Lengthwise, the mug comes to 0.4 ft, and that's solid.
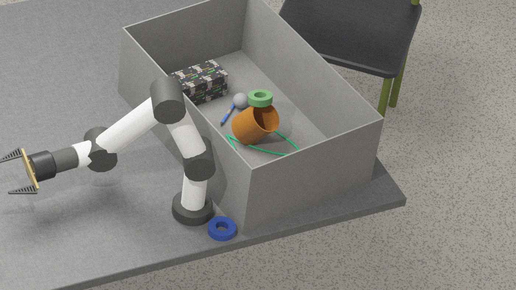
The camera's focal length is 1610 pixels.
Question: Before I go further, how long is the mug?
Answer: 0.4 ft

